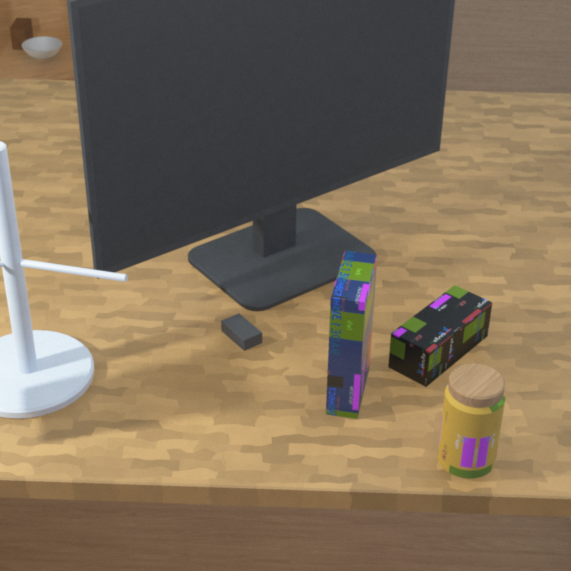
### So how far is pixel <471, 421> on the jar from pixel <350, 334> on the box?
I'd say 160 mm.

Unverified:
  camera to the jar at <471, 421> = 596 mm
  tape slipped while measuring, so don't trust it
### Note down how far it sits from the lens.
Depth: 1165 mm.

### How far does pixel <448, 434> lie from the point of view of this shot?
1193 mm or so.

